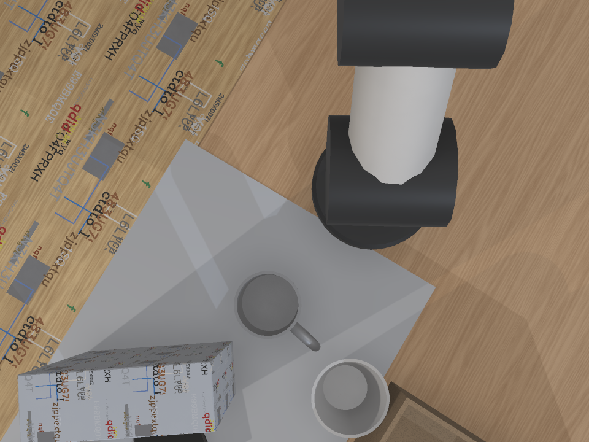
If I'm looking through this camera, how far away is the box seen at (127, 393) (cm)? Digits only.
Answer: 63.1
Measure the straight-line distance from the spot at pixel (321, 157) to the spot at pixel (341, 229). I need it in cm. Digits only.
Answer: 7.9
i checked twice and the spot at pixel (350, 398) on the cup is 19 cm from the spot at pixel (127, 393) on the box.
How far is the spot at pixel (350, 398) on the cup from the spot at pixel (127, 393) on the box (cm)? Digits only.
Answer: 19
